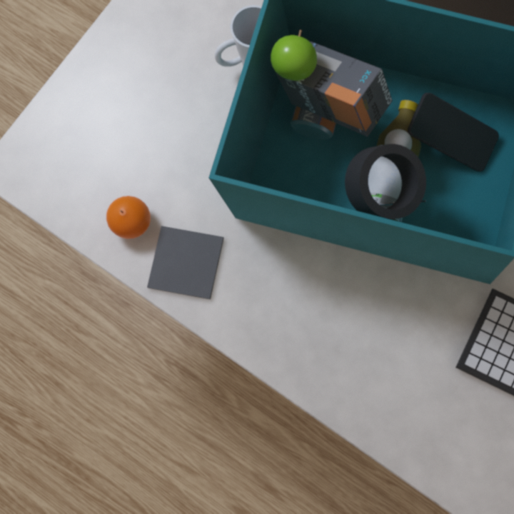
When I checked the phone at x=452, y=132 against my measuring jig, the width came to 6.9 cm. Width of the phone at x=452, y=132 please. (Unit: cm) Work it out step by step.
Physical size ≈ 6.9 cm (as stated)
So the width is 6.9 cm.
